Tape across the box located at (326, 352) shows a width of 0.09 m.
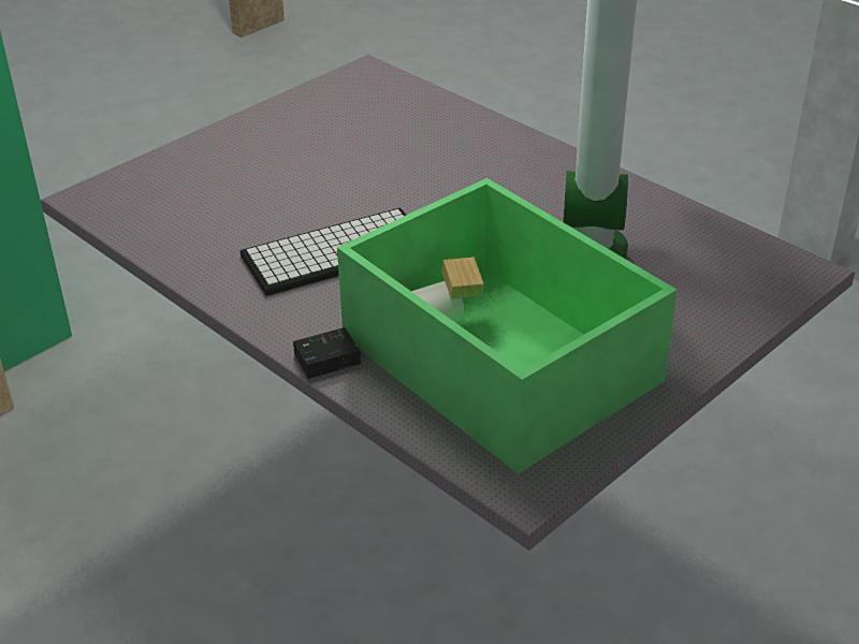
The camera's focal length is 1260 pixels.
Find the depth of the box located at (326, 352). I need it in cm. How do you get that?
Actual span = 9.0 cm, as given
Edges: (298, 360), (355, 345)
Span in pixels = √((355 - 298)² + (360 - 345)²) = 59 px
Depth = focal length · actual span / span in pixels = 1260 · 9.0 / 59 = 192.2 cm
